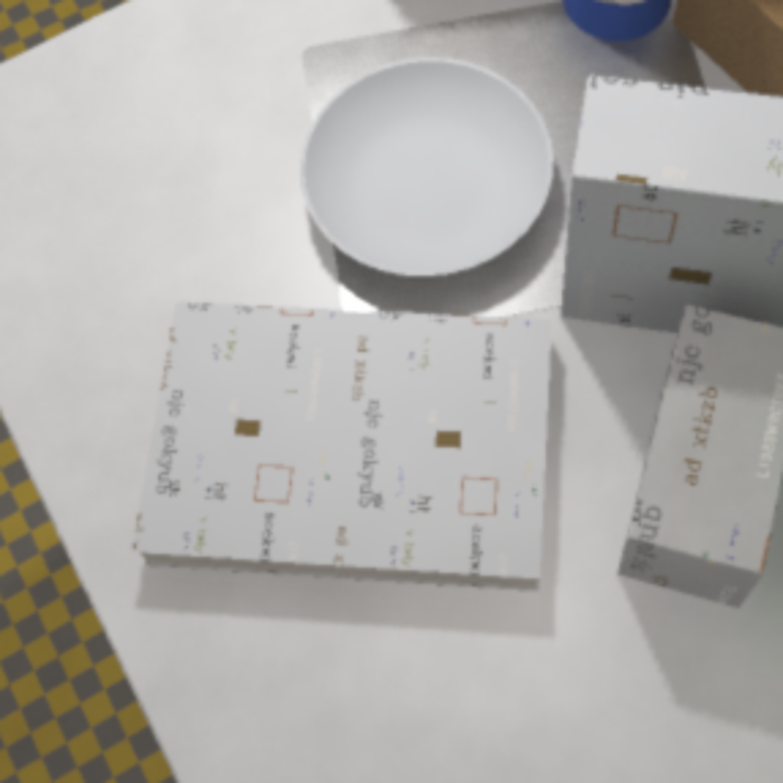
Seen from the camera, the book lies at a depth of 76 cm.
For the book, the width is 16 cm.
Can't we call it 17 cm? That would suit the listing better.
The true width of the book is 16 cm.
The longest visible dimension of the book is 23 cm.
